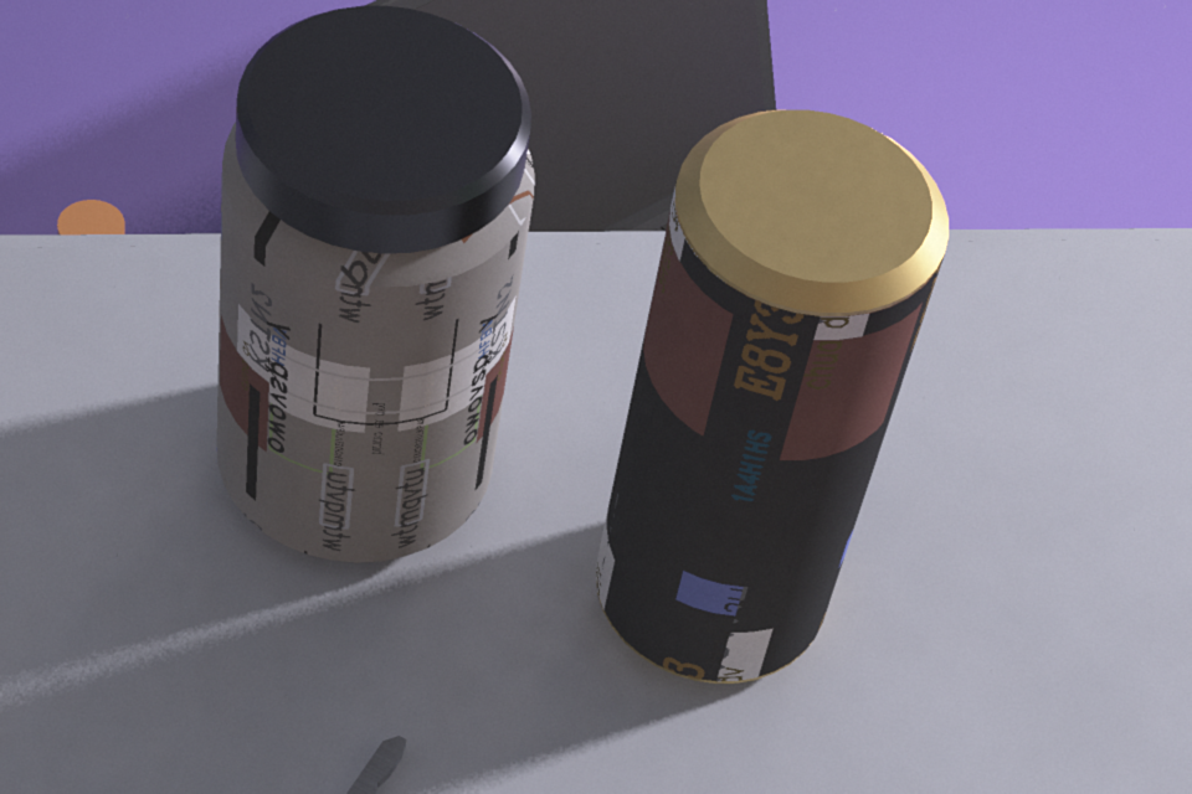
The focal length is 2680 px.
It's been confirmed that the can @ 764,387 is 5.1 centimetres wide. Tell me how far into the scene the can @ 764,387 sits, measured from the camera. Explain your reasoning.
Physical span = 5.1 cm, as given
Opposite edges: (640, 356), (883, 436)
Apparent span = √((883 − 640)² + (436 − 356)²) = 256 px
Distance from the camera = focal length × physical span ÷ apparent span = 2680 × 5.1 ÷ 256 = 53.4 cm
